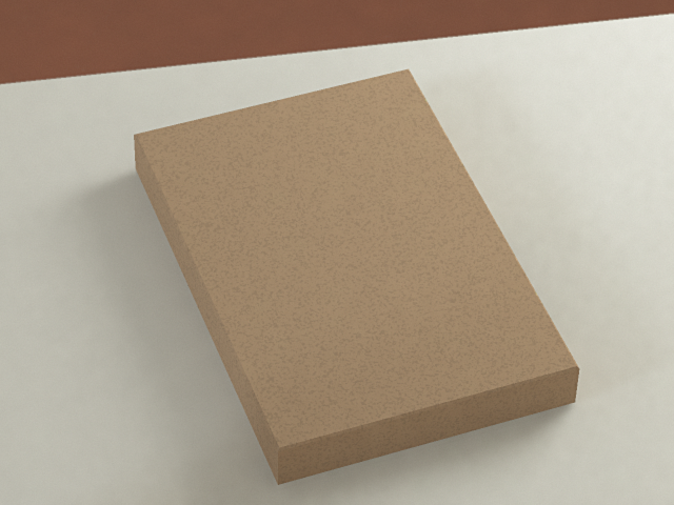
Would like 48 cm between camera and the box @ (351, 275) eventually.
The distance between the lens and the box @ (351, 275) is 96.7 cm.
